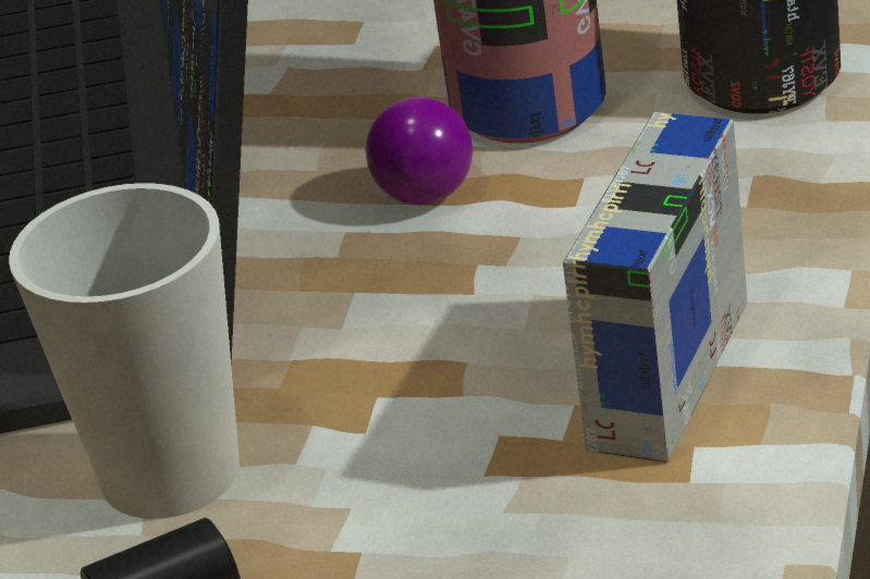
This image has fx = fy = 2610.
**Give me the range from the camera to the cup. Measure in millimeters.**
791

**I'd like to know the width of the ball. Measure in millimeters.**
39

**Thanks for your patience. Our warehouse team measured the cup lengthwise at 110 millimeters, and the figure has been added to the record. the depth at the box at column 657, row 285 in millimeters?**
829

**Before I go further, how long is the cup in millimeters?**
110

